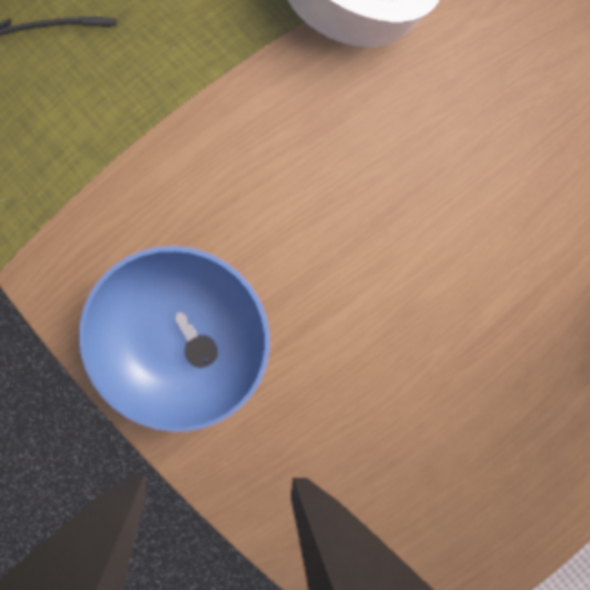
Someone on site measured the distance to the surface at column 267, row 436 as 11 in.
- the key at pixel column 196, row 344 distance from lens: 10 in
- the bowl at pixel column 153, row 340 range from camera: 9.9 in
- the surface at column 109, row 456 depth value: 34.5 in
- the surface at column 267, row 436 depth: 11 in
